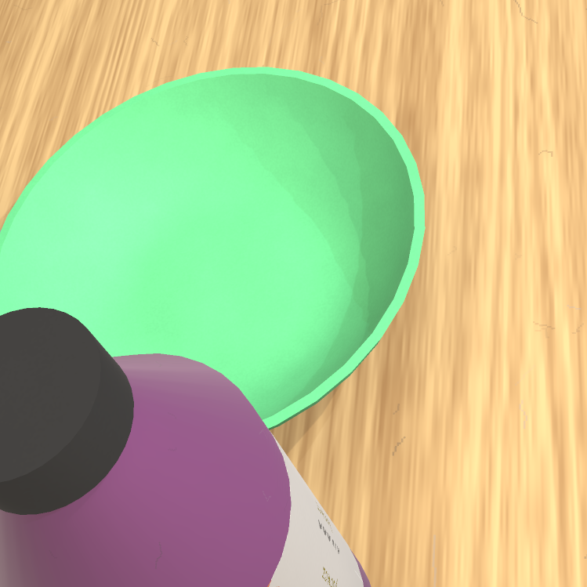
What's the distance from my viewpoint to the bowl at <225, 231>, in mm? 342
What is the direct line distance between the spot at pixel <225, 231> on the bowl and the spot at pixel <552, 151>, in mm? 110
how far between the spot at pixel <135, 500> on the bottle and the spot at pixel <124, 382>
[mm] 19
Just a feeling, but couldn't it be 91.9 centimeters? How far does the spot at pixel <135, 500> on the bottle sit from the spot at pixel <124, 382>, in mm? 19
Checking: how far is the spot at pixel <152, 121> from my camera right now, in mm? 350
